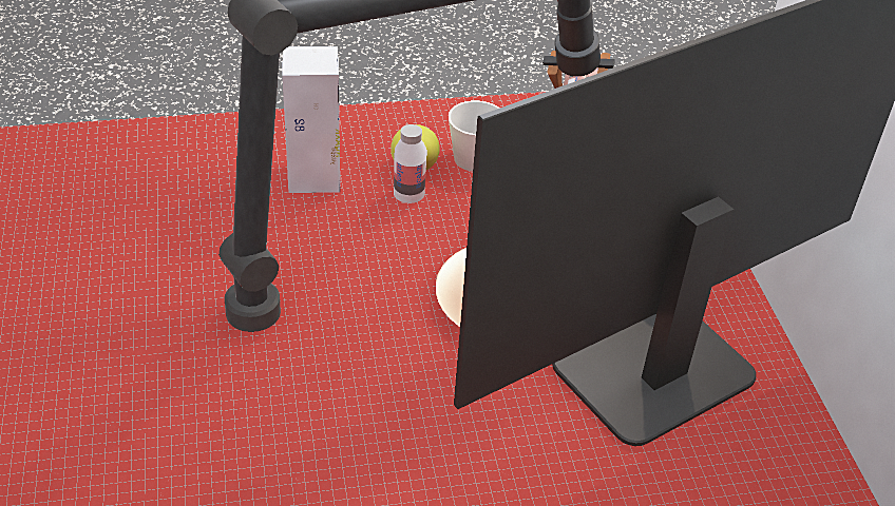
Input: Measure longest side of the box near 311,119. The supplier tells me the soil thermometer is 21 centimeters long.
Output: 22 centimeters
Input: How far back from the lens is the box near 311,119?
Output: 161 centimeters
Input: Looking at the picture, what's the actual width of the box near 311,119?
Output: 7 centimeters
